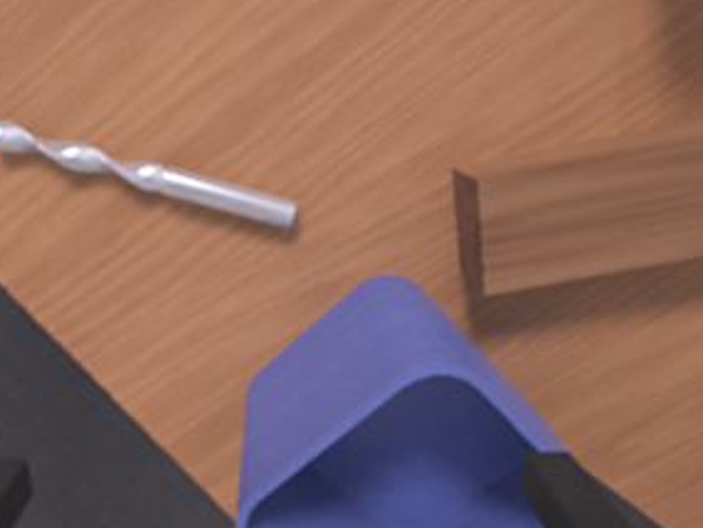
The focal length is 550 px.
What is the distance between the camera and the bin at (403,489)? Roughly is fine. 25 centimeters
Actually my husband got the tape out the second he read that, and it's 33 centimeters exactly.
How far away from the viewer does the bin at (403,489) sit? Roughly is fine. 33 centimeters
